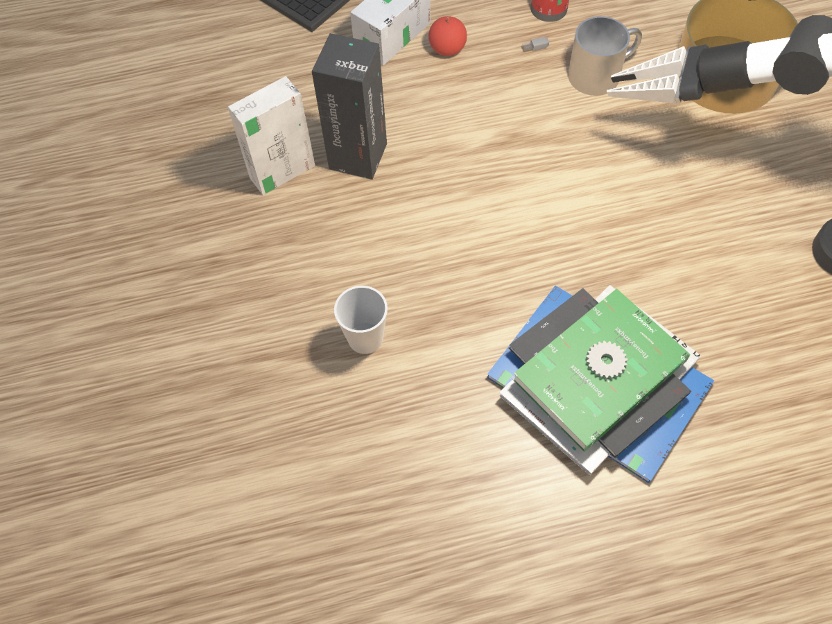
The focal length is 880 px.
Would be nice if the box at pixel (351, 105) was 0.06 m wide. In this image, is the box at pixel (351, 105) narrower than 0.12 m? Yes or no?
Yes.
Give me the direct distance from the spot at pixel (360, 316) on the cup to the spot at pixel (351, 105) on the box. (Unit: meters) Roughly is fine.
0.29 m.
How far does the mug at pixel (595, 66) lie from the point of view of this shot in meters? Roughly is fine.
1.35 m.
